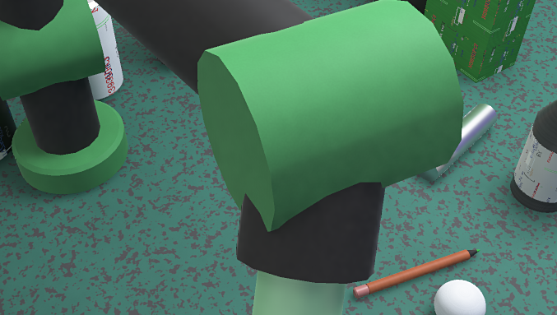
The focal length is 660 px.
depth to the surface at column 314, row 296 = 288 mm
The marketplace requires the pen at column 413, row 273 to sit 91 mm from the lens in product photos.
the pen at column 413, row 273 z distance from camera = 567 mm
